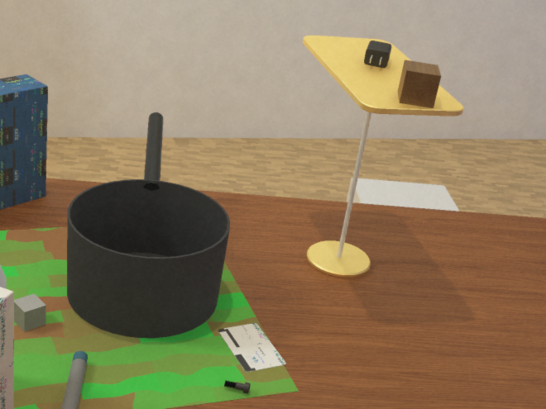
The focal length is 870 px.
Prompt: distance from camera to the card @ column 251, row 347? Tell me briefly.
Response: Approximately 1.061 metres.

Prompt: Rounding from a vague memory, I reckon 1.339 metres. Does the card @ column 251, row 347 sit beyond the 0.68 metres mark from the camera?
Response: yes

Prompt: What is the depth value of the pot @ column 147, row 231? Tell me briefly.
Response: About 1.199 metres.

